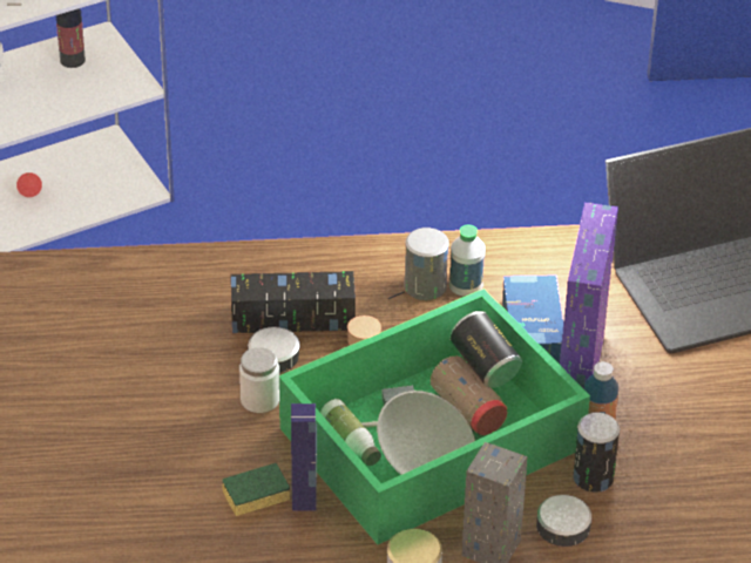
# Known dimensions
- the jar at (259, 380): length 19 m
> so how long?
That 19 m doesn't fit this picture. I'd estimate 0.11 m.
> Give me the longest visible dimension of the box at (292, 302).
roughly 0.21 m
